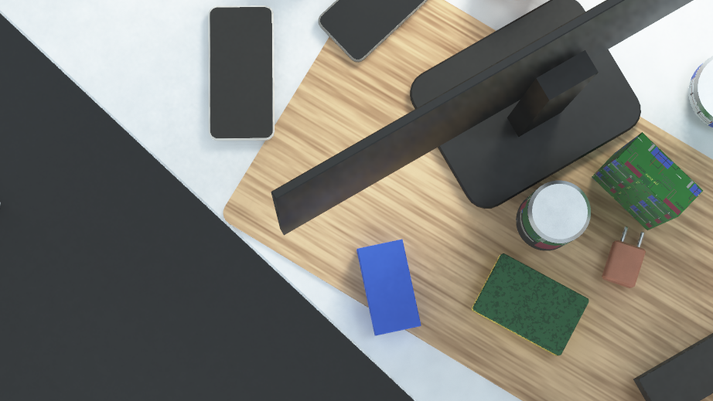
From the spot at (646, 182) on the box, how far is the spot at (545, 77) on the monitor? approx. 0.18 meters
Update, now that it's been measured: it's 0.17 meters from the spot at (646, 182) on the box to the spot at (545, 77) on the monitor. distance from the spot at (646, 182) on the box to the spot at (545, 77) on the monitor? 0.17 meters
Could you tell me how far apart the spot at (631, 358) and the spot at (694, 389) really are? approx. 0.07 meters
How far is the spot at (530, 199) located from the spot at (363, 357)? approx. 0.97 meters
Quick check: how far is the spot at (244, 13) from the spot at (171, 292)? approx. 0.89 meters
